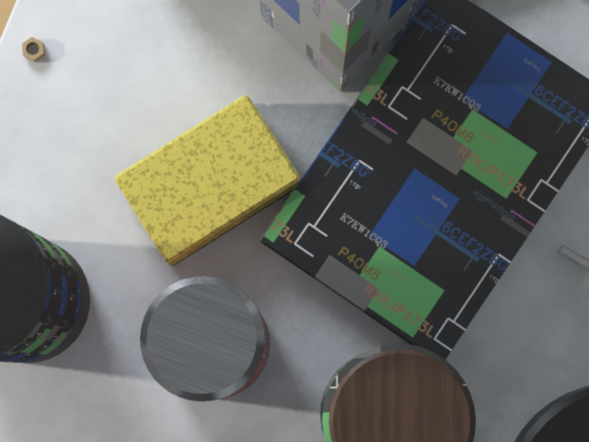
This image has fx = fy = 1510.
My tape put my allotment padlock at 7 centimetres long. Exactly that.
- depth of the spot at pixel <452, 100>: 90.7 centimetres
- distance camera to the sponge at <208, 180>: 89.5 centimetres
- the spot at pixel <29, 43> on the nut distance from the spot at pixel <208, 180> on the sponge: 14.6 centimetres
